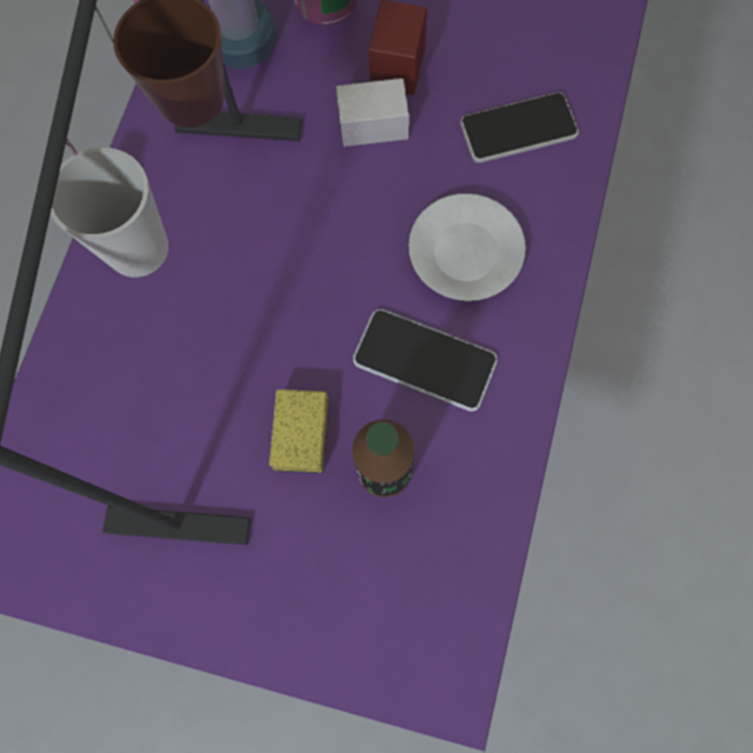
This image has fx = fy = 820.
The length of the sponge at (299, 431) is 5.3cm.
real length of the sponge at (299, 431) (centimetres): 5.3
